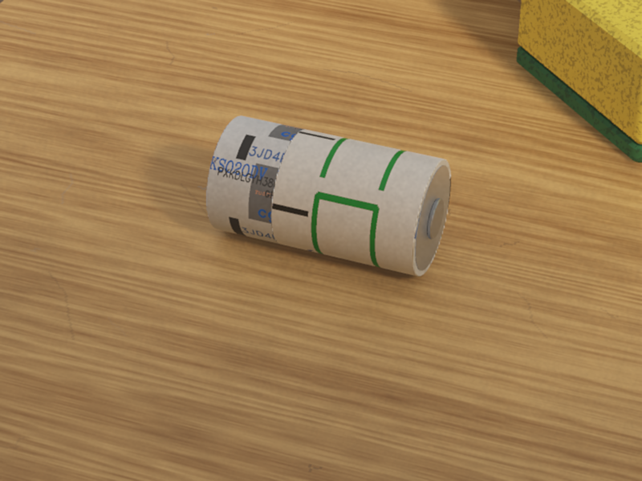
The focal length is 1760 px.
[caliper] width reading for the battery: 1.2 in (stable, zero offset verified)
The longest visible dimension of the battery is 2.5 in.
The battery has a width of 1.2 in.
